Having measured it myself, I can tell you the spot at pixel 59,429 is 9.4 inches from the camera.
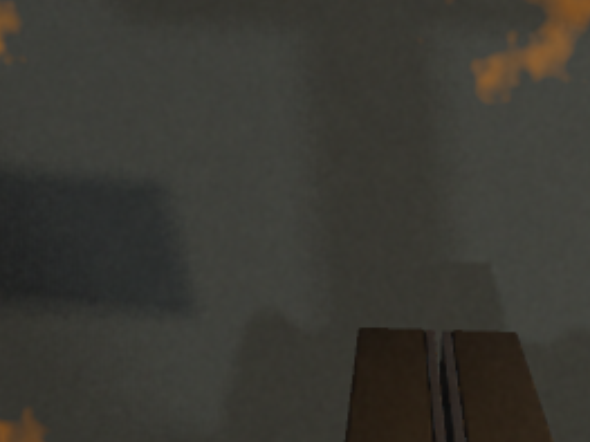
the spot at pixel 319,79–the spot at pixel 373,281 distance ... 1.6 inches
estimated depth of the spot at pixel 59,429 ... 9.4 inches
